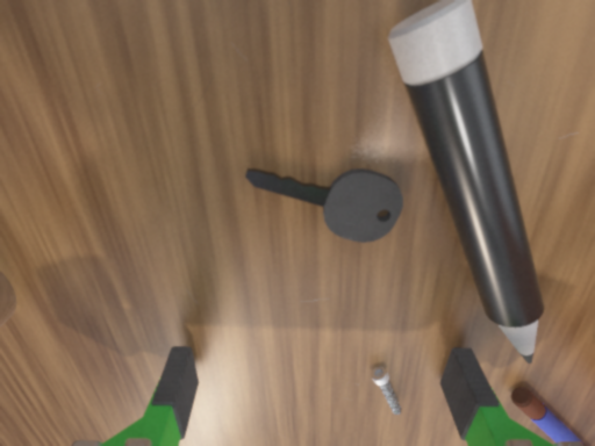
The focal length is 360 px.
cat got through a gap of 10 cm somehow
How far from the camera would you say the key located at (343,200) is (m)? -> 0.099 m.
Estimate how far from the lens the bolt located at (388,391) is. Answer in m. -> Roughly 0.138 m from the viewpoint.
